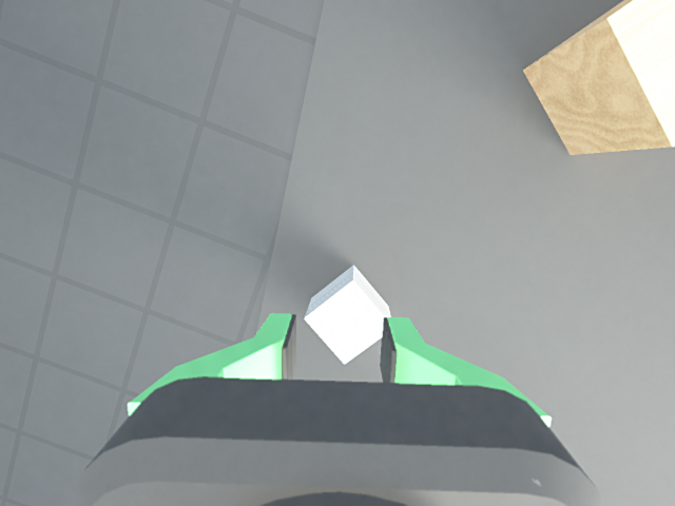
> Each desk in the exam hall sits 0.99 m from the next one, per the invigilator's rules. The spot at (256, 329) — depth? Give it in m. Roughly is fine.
0.21 m
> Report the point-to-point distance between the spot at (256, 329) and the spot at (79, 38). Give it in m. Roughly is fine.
0.17 m
